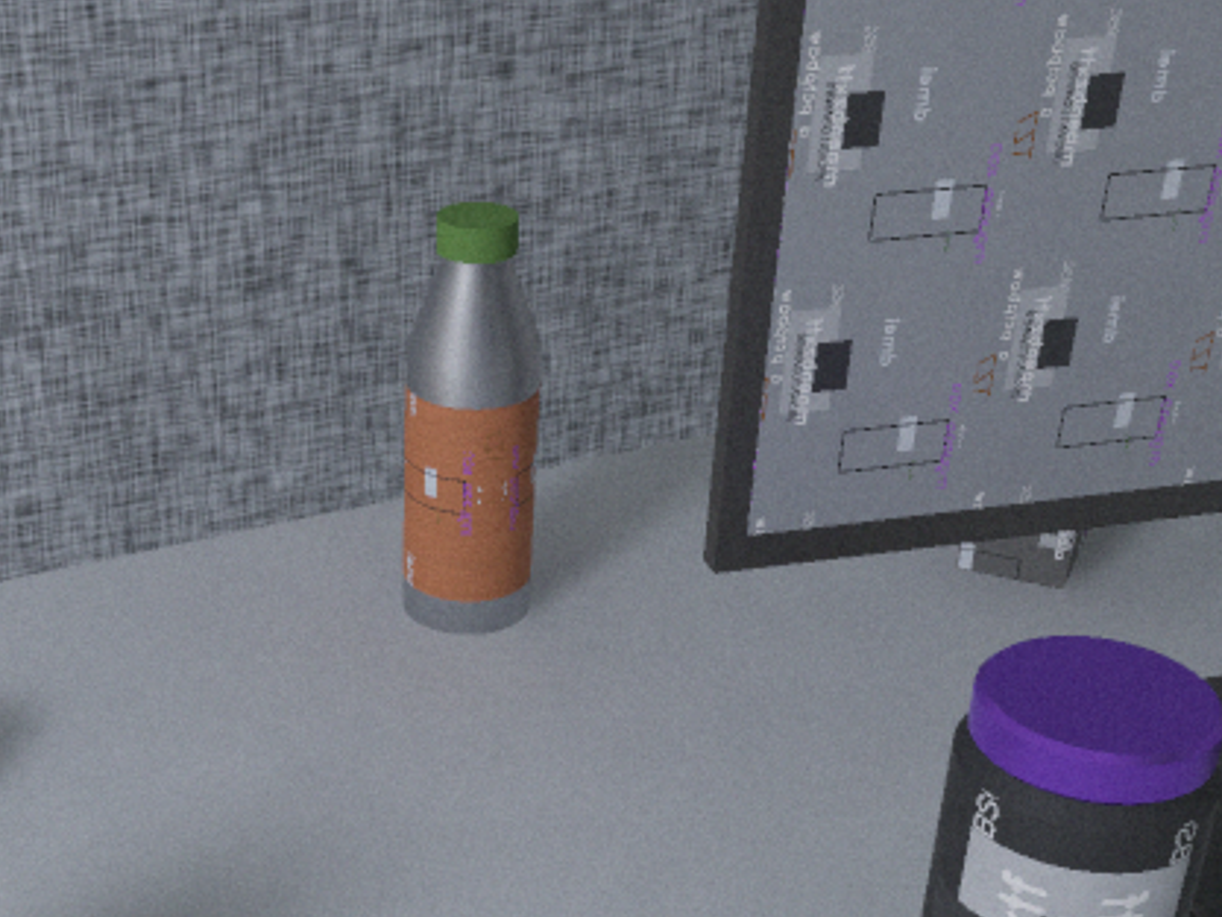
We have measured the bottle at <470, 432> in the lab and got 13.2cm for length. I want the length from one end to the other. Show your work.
Real span = 13.2 cm (given)
Answer: 13.2 cm
